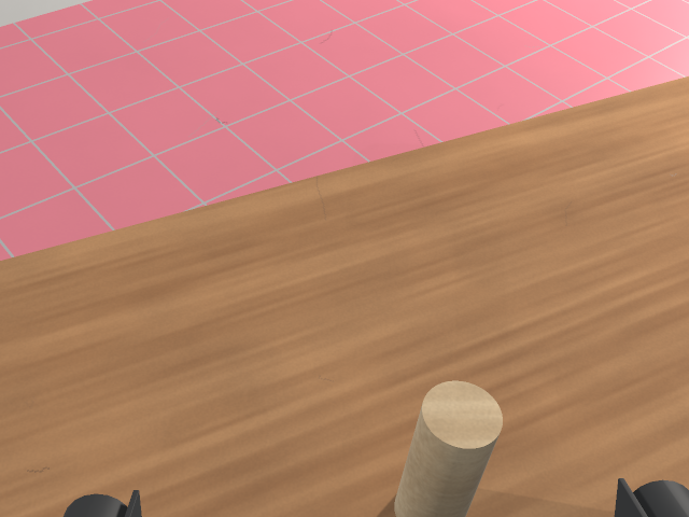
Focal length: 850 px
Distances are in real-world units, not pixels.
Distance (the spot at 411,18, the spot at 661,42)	5 inches
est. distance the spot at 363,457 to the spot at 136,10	10 inches
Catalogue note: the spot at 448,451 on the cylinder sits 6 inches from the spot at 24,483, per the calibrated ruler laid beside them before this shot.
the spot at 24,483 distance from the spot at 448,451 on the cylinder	6 inches
